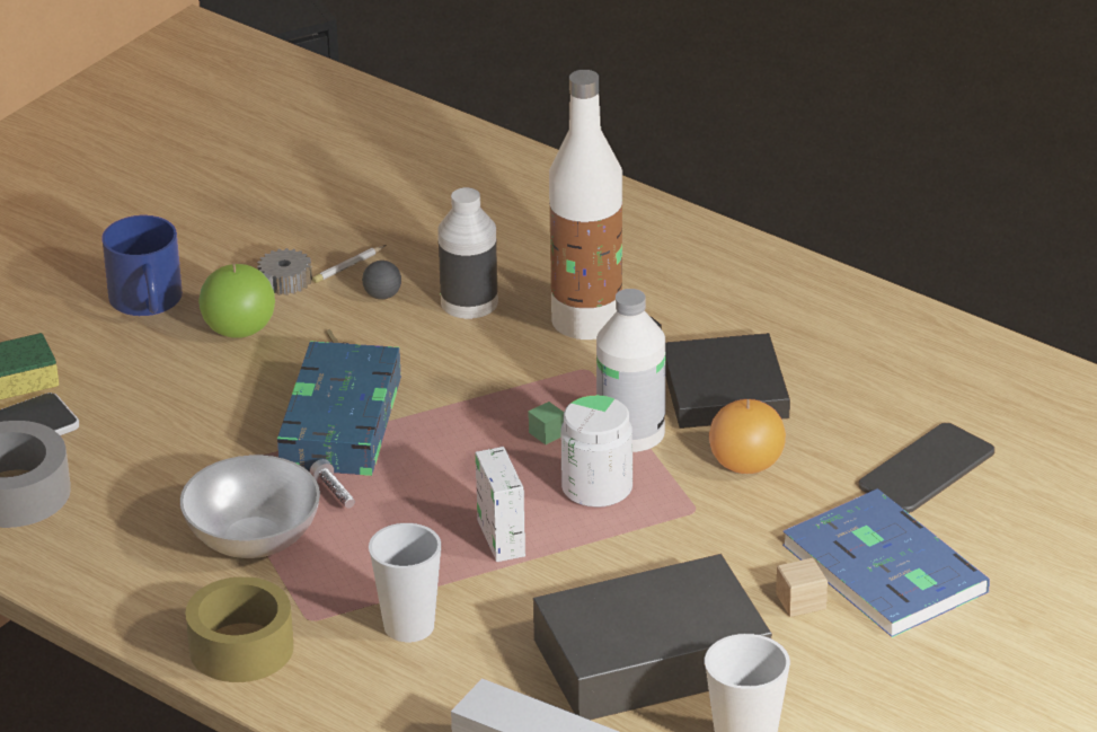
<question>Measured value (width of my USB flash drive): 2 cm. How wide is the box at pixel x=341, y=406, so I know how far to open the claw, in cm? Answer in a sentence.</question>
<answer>The physical width of the box at pixel x=341, y=406 comes out to 11 centimeters.</answer>
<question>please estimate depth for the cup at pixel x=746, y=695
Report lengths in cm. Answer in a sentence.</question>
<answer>The depth at the cup at pixel x=746, y=695 is 325 centimeters.</answer>
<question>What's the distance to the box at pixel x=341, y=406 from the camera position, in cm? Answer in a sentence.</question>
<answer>The depth at the box at pixel x=341, y=406 is 370 centimeters.</answer>
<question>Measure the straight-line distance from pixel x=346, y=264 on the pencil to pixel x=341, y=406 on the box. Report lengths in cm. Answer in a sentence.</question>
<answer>The Euclidean distance from pixel x=346, y=264 on the pencil to pixel x=341, y=406 on the box measures 31 centimeters.</answer>
